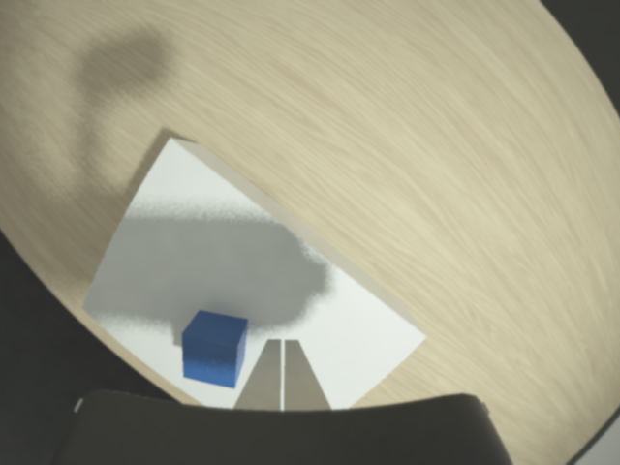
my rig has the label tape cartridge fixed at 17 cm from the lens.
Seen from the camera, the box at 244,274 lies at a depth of 18 cm.
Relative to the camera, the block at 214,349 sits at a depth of 15 cm.
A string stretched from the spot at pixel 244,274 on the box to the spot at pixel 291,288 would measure 3 cm.
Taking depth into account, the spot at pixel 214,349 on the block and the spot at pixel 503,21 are 38 cm apart.
